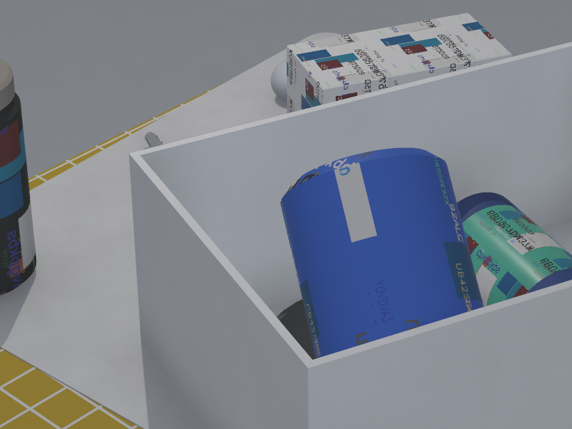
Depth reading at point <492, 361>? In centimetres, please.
Point <492, 361> sits about 79.2 cm away.
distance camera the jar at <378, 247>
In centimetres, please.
Depth: 82.6 cm.
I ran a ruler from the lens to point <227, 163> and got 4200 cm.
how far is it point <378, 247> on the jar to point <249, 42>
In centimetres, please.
~232.3 cm
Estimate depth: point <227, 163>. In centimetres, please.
About 92 cm, going by the photo. Is 4200 cm a typo?
